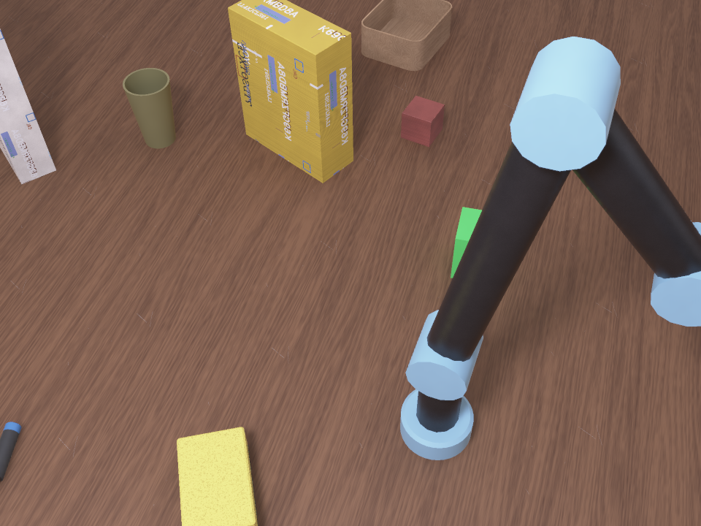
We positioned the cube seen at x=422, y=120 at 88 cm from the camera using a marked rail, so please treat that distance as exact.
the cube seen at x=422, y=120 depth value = 88 cm
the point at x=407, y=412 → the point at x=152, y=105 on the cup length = 44 cm
